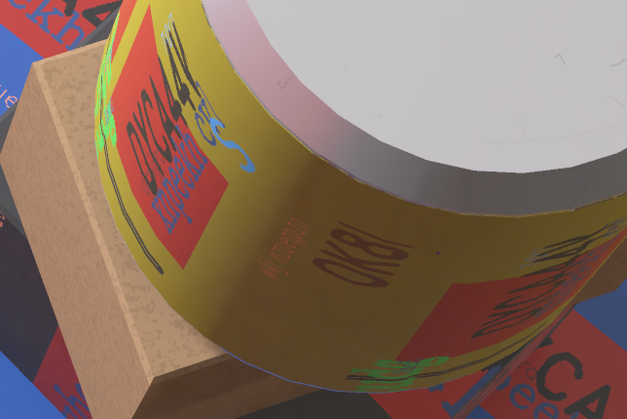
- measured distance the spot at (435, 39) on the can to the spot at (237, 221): 54 mm
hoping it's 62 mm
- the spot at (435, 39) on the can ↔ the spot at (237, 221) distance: 54 mm
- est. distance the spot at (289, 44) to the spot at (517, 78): 27 mm
